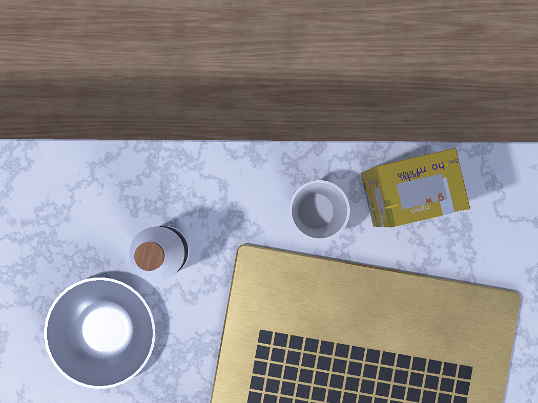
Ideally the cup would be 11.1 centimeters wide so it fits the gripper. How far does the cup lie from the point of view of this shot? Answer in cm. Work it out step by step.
True size ≈ 7.2 cm
Opposite edges: (289, 210), (349, 210)
Size in the image = 349 − 289 = 60 px
Focal length ≈ 1120 px
Distance = focal length × true size ÷ size in the image = 1120 × 7.2 ÷ 60 = 134.4 cm
